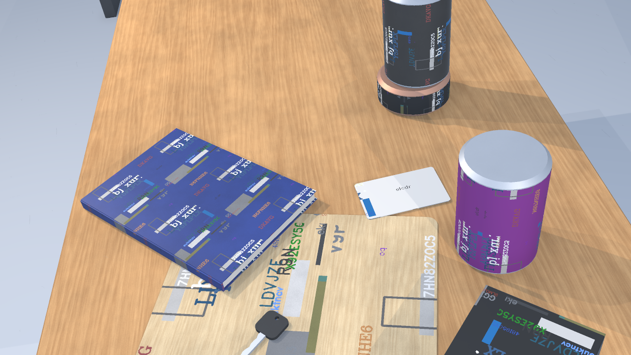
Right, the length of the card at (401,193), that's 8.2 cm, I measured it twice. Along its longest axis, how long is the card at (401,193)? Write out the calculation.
True span: about 8.2 cm, as given
There's nothing to calculate: the length is 8.2 cm.
